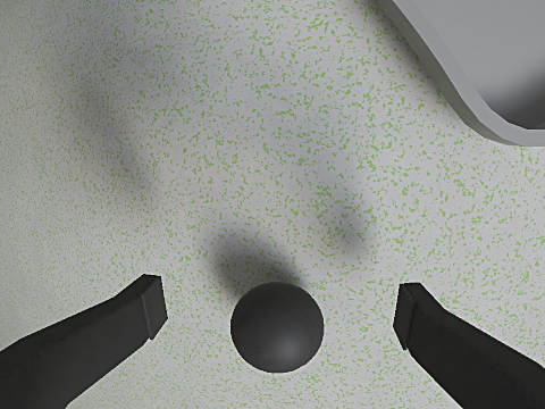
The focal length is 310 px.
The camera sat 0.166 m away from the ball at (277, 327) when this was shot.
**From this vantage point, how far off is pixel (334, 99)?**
approximately 0.182 m

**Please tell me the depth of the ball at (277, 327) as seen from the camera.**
0.166 m

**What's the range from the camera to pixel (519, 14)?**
approximately 0.125 m

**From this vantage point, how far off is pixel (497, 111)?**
approximately 0.146 m

